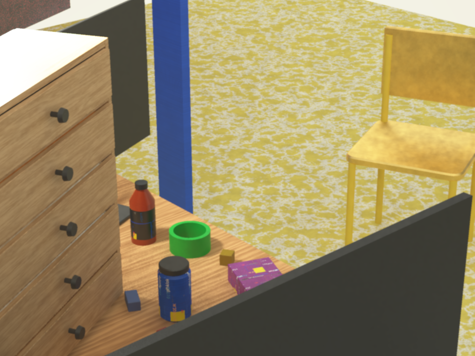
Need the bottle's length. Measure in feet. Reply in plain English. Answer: The true length of the bottle, not its pixel size, is 0.5 ft.
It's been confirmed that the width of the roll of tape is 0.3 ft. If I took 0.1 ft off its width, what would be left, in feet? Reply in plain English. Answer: That would be 0.2 ft.
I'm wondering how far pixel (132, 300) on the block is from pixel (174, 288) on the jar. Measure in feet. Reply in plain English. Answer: The distance from pixel (174, 288) on the jar to pixel (132, 300) on the block is 0.4 ft.
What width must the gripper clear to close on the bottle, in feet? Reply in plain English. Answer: In reality, the bottle is 0.2 ft wide.
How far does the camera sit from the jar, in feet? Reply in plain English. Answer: In camera coordinates, the jar has a depth of 6.7 ft.
